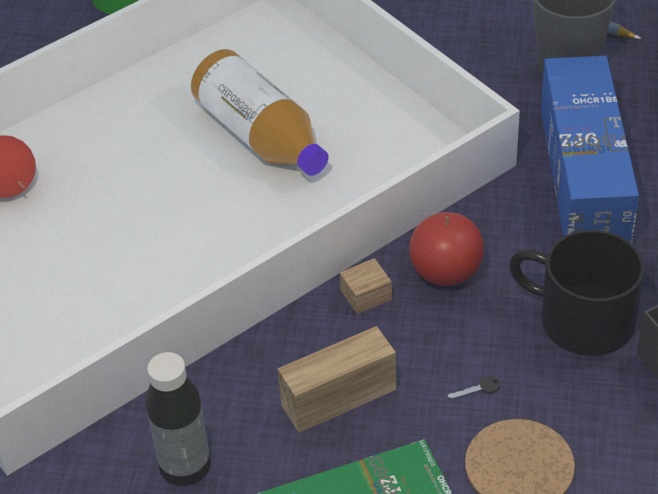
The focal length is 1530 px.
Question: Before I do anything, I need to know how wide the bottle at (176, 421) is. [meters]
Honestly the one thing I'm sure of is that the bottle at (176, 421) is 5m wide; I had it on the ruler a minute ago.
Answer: 5m can't be right. It looks like about 0.04m.

